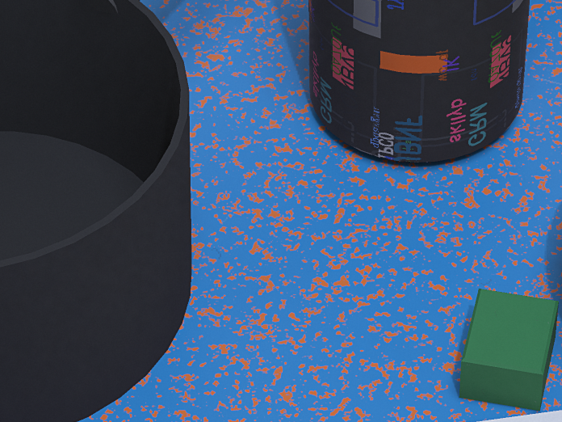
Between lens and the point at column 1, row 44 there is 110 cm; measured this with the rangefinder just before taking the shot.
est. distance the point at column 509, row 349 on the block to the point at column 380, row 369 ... 6 cm
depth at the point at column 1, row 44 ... 110 cm
